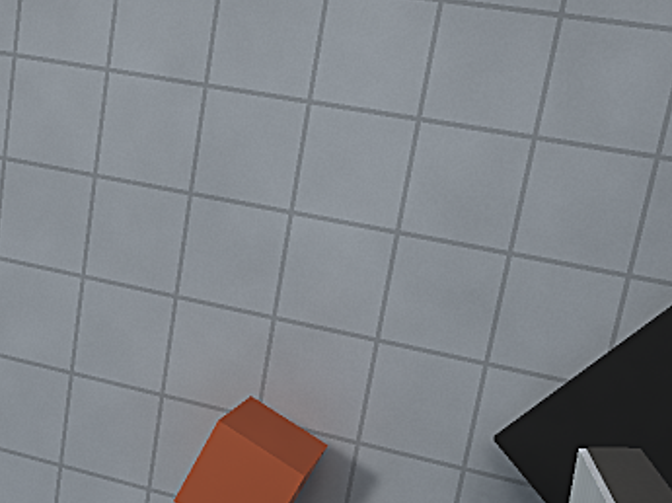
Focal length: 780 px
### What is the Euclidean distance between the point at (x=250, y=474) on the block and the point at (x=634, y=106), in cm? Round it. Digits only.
16

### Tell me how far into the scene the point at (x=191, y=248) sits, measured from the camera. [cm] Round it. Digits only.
27

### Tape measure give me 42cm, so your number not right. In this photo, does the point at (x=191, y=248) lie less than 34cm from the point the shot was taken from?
Nope.

